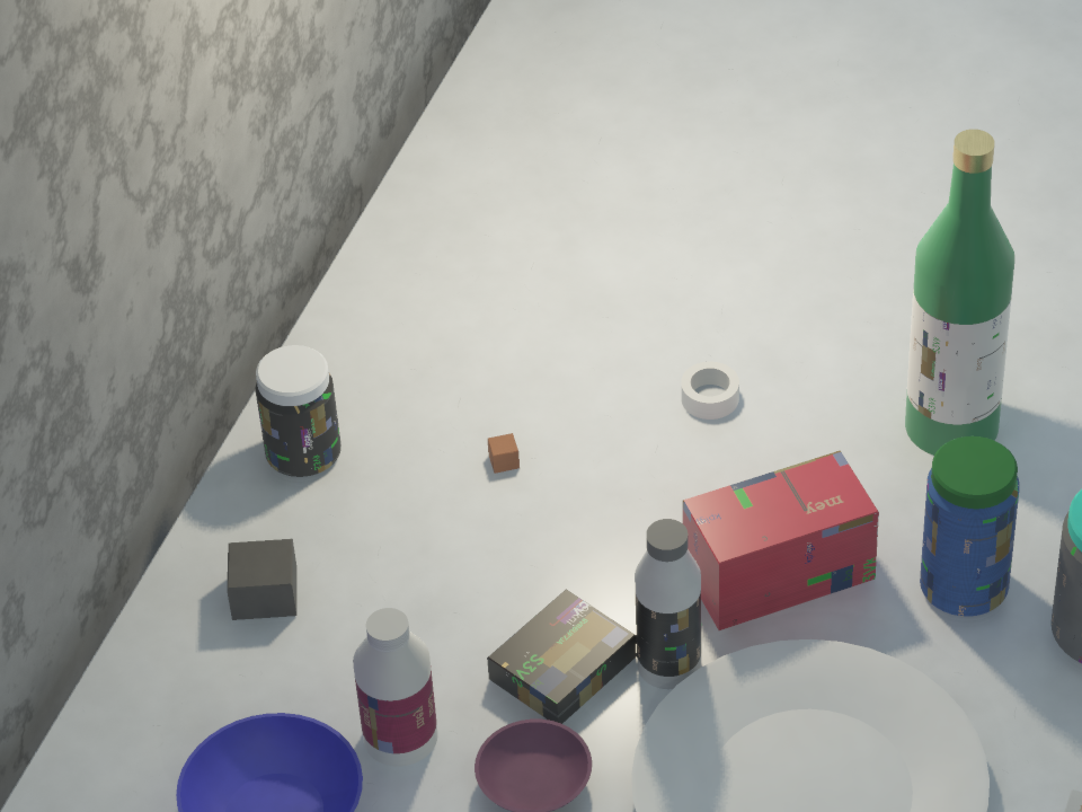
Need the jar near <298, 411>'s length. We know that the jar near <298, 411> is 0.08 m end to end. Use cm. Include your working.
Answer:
Real size = 8.0 cm (given)
No estimate is needed, so the answer is 8.0 cm.
